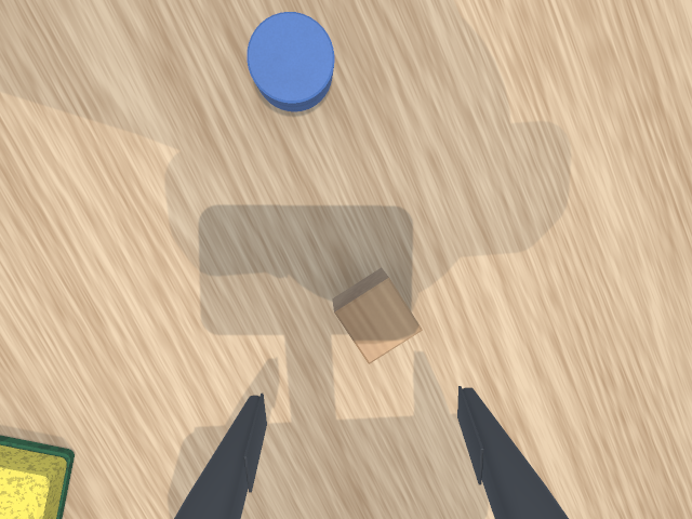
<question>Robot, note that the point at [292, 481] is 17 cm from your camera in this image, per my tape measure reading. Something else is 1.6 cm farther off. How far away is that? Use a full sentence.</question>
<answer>That comes to 18.6 cm.</answer>
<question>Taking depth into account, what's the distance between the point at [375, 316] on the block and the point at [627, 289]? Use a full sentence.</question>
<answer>Taking depth into account, the point at [375, 316] on the block and the point at [627, 289] are 8.9 cm apart.</answer>
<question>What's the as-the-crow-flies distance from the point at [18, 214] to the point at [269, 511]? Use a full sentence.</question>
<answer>In the real scene, the point at [18, 214] and the point at [269, 511] are separated by 12.6 cm, point to point.</answer>
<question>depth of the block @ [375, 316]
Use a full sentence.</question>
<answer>The range from the camera to the block @ [375, 316] is 14.4 cm.</answer>
